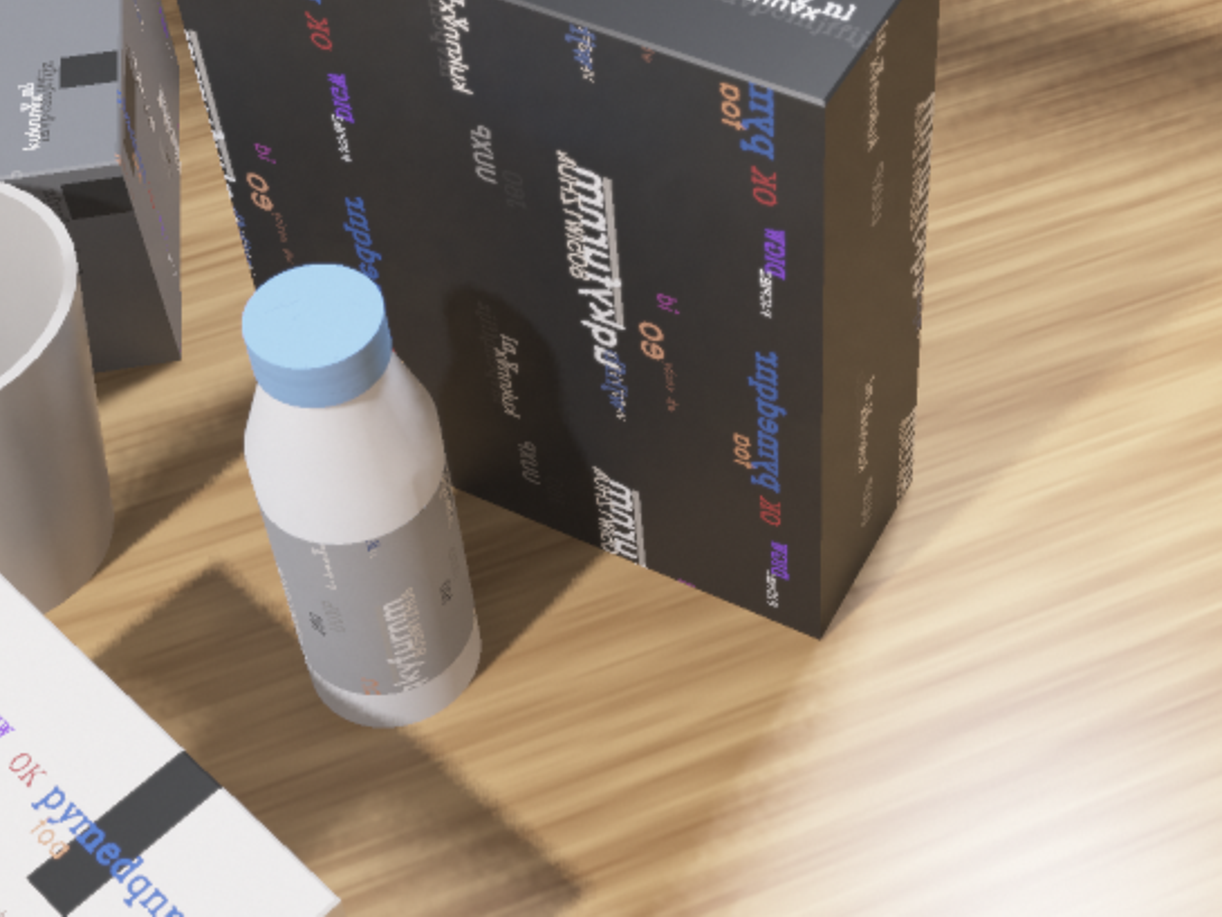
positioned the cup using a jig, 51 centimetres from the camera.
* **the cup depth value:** 51 centimetres
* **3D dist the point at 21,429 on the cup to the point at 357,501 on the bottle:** 9.3 centimetres
